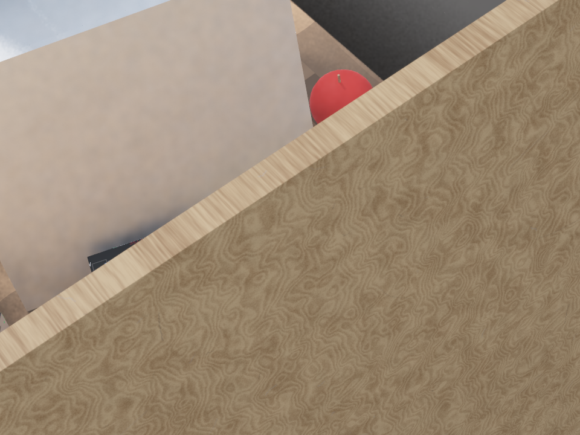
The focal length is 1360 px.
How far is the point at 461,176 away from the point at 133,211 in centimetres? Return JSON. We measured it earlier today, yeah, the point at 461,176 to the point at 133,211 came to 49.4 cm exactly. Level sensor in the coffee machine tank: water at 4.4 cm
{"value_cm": 49.4}

